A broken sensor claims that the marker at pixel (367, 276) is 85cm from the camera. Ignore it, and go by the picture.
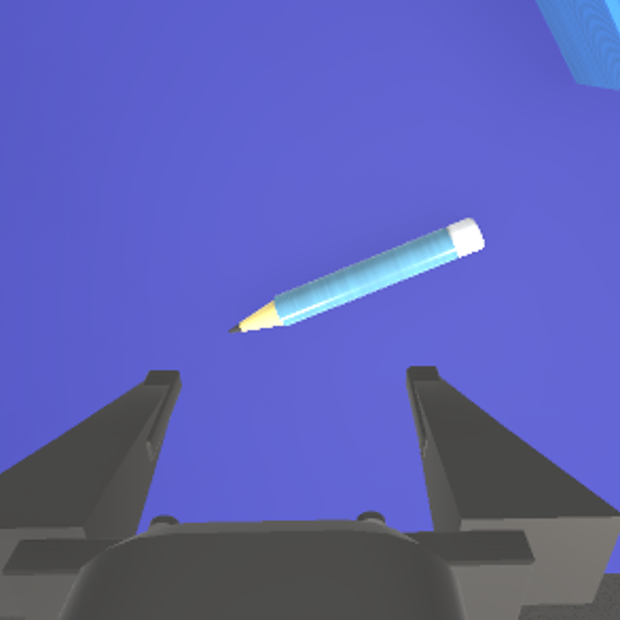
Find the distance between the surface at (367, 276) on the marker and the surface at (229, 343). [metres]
0.076

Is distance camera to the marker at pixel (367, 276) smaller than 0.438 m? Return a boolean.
True

